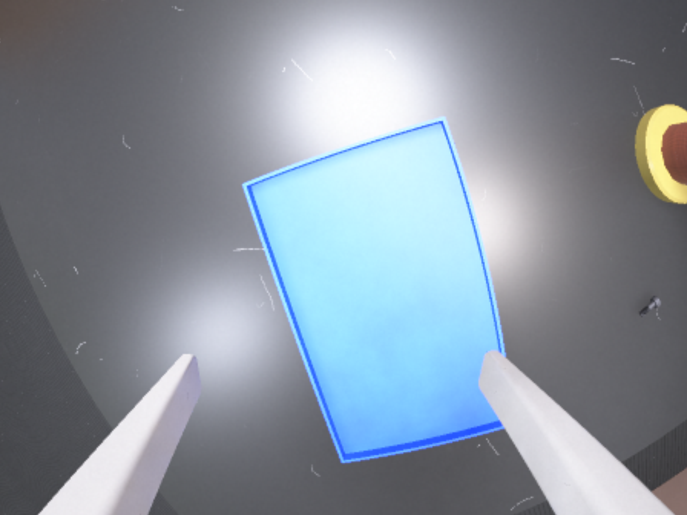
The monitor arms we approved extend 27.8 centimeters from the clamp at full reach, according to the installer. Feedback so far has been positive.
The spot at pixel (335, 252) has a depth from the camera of 30.7 centimeters.
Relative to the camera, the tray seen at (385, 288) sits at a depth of 30.7 centimeters.
